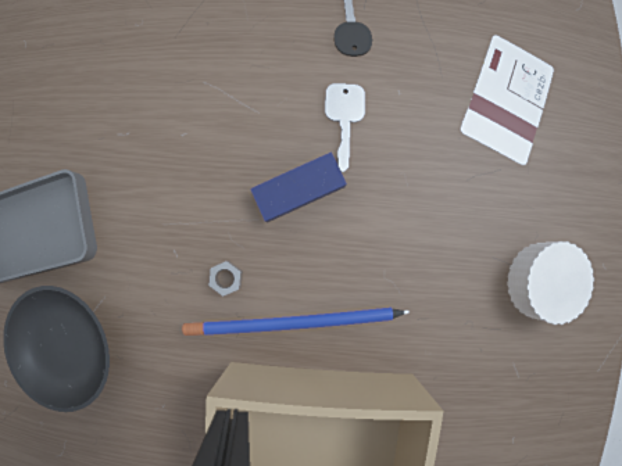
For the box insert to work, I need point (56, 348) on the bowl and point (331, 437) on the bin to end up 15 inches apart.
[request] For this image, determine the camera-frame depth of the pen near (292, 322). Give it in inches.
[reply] 10.9 inches
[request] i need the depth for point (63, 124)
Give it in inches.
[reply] 11.4 inches
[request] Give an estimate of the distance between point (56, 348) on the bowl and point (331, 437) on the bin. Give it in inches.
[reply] 8.1 inches
